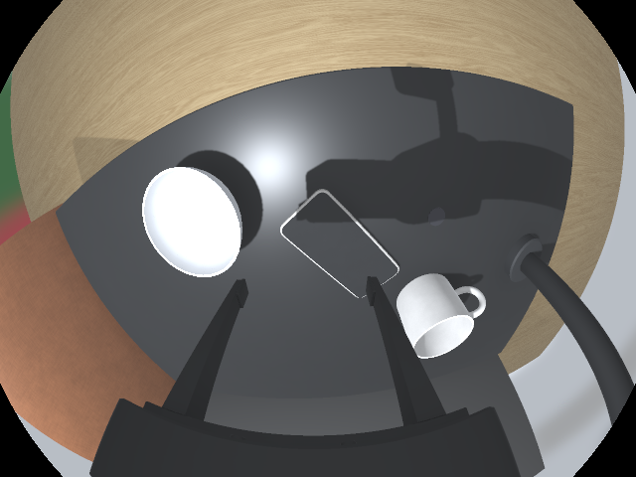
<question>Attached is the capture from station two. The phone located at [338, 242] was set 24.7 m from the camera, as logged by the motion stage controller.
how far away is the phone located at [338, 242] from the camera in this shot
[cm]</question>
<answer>About 24.7cm, going by the photo. Is 24.7 m a typo?</answer>
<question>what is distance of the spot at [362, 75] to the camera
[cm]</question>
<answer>Its depth is about 16.8cm.</answer>
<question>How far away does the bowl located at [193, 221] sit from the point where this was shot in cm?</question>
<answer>It's roughly 24cm from the lens.</answer>
